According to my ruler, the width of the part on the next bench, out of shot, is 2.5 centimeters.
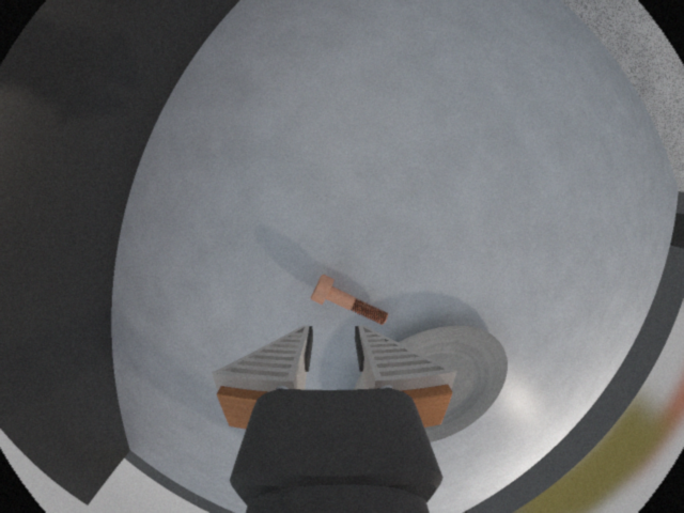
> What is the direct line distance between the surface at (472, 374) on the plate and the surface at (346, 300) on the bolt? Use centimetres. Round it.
22 centimeters
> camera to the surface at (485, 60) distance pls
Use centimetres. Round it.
20 centimeters
